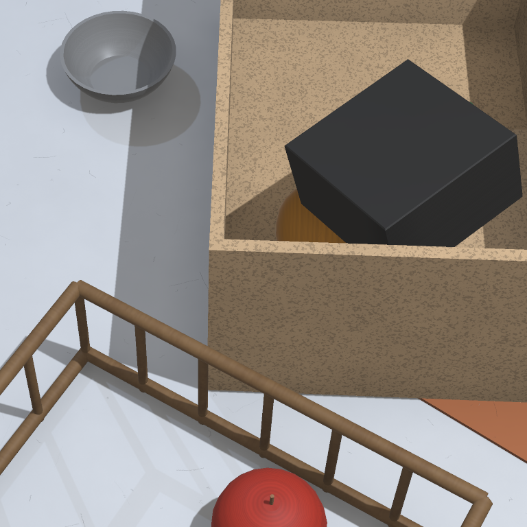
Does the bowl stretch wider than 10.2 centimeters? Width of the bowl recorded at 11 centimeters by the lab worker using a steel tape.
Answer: Yes
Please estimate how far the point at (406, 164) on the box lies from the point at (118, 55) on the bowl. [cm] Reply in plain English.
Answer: Measured point to point, the point at (406, 164) on the box and the point at (118, 55) on the bowl are 41 centimeters apart.
